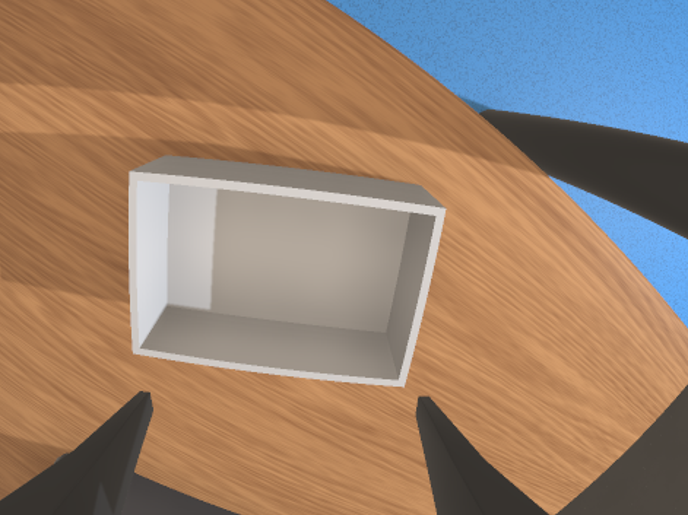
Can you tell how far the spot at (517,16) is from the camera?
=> About 0.84 m
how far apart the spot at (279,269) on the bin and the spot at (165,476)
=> About 0.201 m
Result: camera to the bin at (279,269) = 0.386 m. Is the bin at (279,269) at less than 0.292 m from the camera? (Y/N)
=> N
